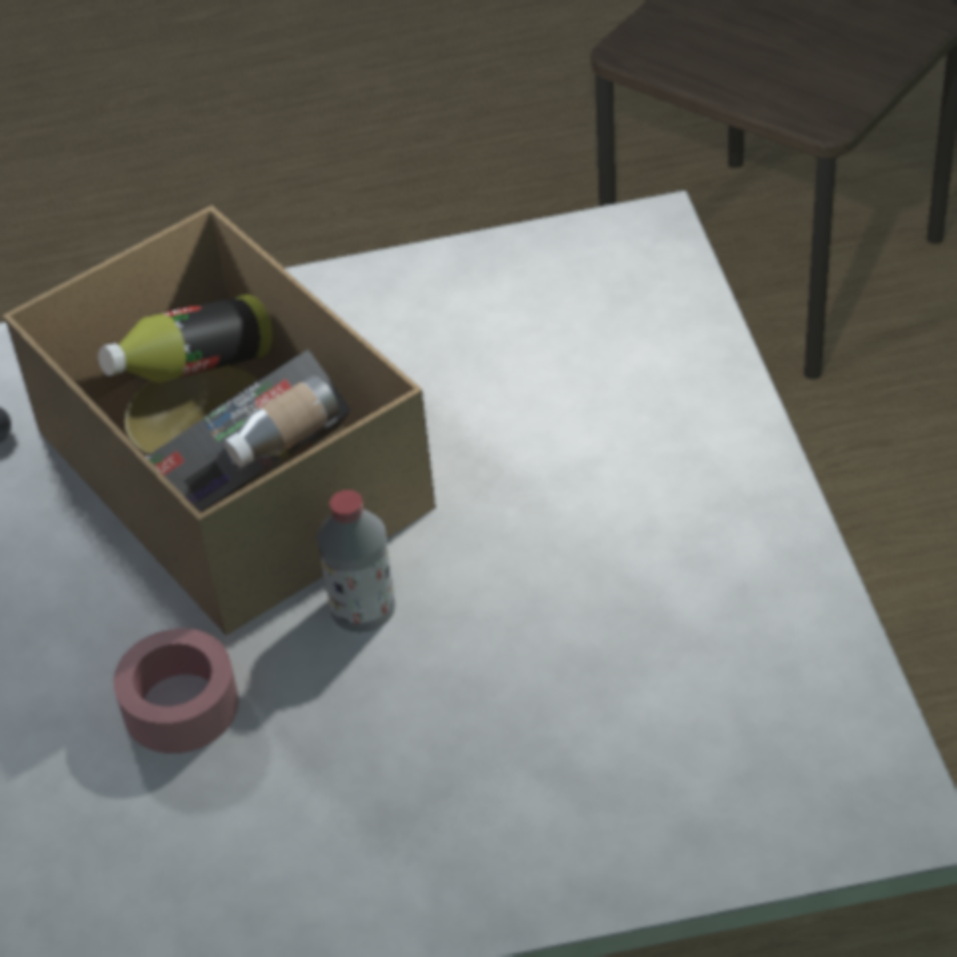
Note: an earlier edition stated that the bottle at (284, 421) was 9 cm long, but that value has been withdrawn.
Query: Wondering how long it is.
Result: Along its longest axis, the bottle at (284, 421) measures 12 cm.
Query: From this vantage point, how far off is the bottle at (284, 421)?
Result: The depth of the bottle at (284, 421) is 210 cm.
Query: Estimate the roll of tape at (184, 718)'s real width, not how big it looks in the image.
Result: Edge to edge, the roll of tape at (184, 718) spans 11 cm.
